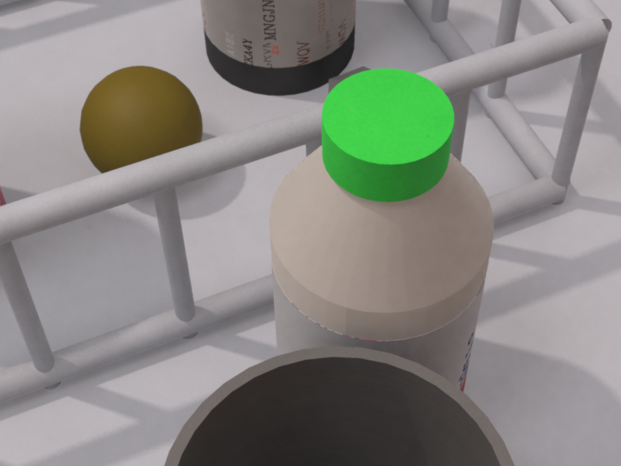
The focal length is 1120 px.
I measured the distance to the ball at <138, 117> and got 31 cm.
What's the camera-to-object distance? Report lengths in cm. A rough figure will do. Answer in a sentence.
The depth of the ball at <138, 117> is 31 cm.
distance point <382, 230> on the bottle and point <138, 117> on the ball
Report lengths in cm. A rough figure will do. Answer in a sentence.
Point <382, 230> on the bottle and point <138, 117> on the ball are 12 cm apart.
